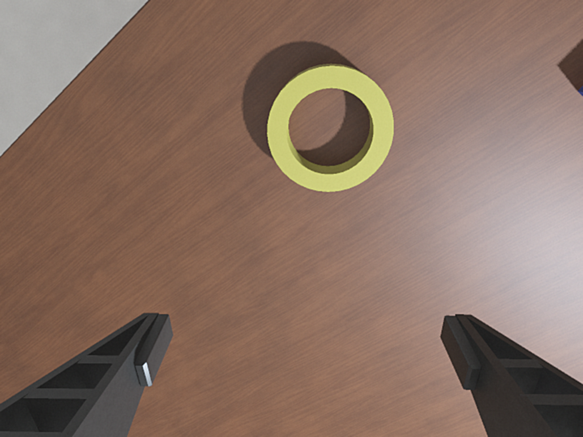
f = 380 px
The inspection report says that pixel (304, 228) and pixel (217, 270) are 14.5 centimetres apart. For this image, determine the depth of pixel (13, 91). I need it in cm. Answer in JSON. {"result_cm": 161.7}
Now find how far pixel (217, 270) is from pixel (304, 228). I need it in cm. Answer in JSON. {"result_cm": 14.5}
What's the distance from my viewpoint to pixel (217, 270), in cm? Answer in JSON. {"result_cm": 55.3}
